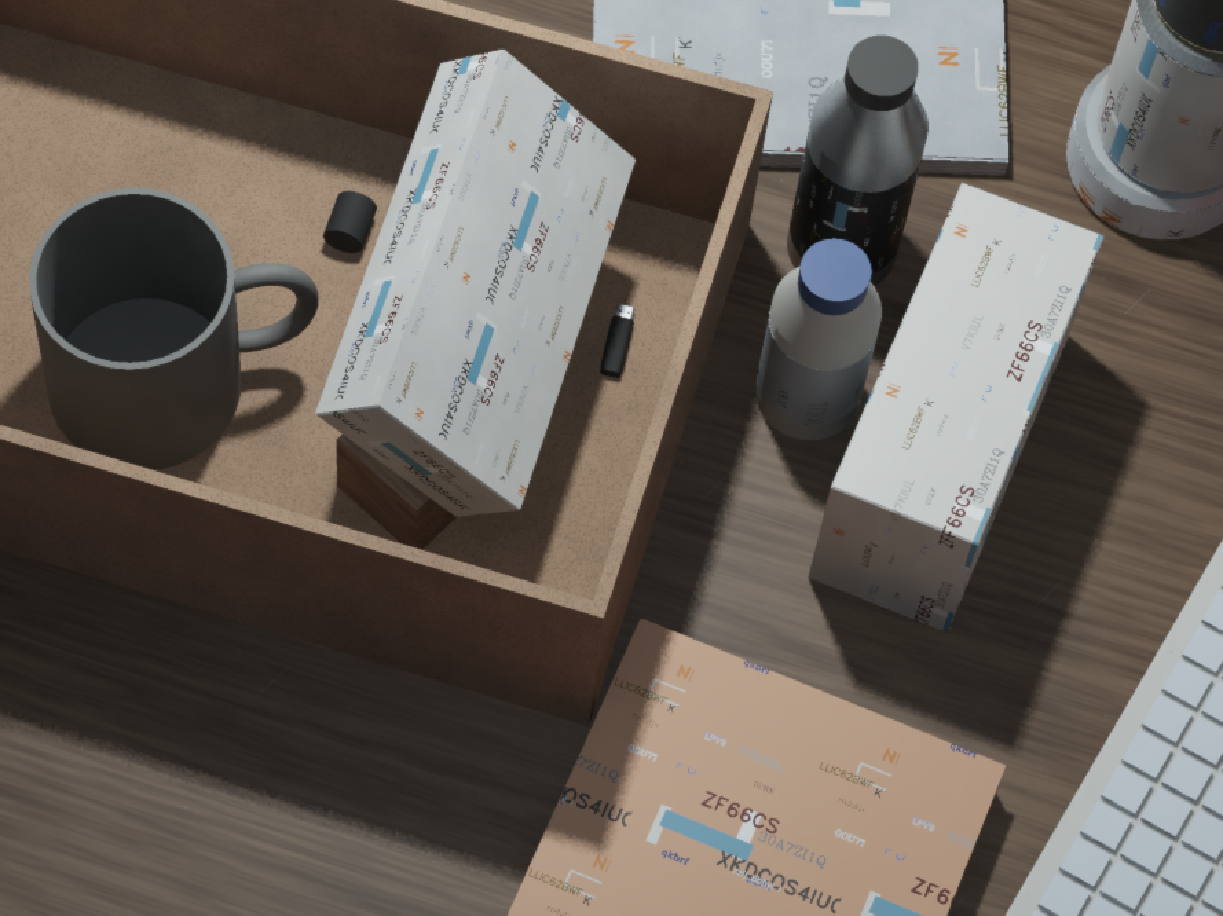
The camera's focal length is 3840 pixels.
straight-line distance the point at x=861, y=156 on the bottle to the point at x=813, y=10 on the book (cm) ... 18
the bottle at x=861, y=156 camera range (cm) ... 165
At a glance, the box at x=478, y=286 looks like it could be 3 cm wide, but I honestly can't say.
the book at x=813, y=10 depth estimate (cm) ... 181
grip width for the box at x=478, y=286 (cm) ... 10
